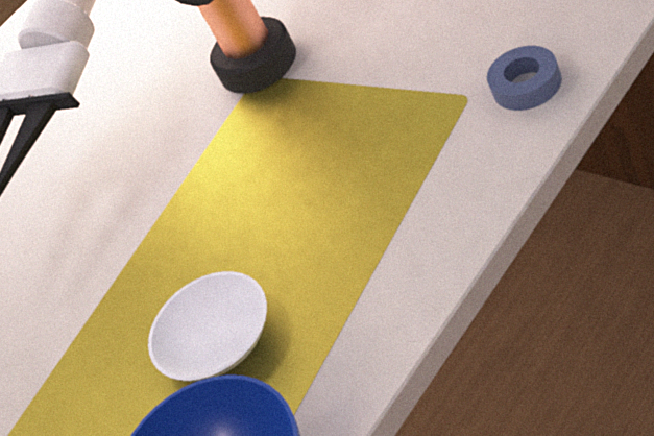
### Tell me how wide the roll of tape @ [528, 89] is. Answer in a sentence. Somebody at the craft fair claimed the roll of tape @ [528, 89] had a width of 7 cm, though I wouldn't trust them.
The physical width of the roll of tape @ [528, 89] comes out to 6 cm.

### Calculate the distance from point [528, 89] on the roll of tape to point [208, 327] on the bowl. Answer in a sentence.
The distance from point [528, 89] on the roll of tape to point [208, 327] on the bowl is 34 cm.

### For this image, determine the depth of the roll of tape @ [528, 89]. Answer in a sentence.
In camera coordinates, the roll of tape @ [528, 89] has a depth of 102 cm.

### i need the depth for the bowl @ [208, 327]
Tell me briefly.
The bowl @ [208, 327] is at a depth of 99 cm.

